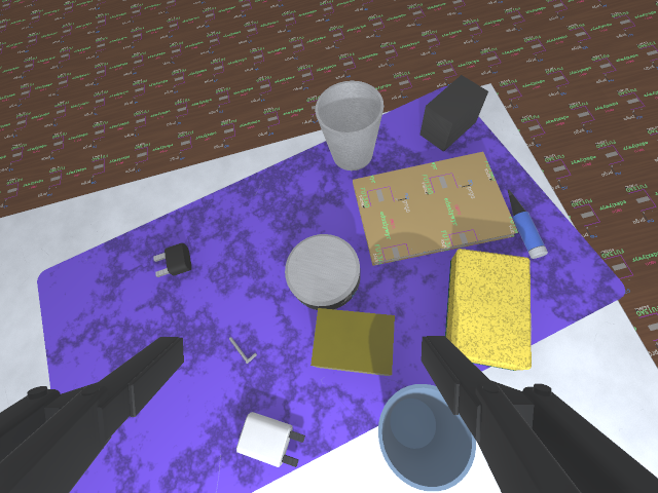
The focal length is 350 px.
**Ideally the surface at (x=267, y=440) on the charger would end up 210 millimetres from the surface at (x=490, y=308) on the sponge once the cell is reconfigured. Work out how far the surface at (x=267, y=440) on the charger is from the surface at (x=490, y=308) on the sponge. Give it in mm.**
258 millimetres

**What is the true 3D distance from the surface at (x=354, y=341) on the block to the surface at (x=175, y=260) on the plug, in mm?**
244 millimetres

